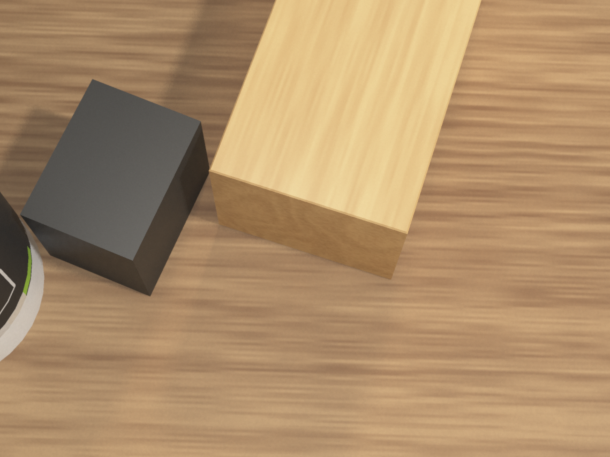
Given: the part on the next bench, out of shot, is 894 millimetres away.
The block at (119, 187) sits 264 millimetres from the camera.
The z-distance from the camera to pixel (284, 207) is 265 millimetres.
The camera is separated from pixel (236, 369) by 285 millimetres.
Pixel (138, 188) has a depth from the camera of 264 millimetres.
